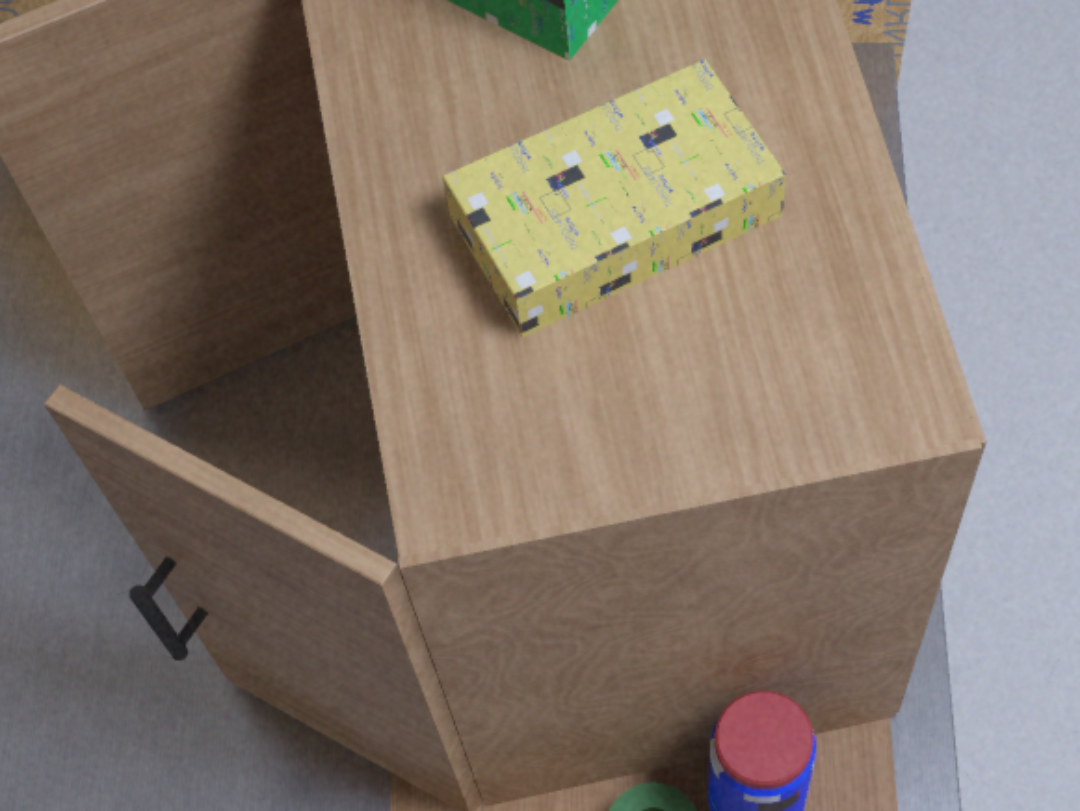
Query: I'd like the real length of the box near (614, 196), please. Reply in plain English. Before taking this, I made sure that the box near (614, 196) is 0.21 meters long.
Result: That's given as 0.21 meters.
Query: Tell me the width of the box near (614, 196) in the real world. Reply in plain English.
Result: 0.12 meters wide.
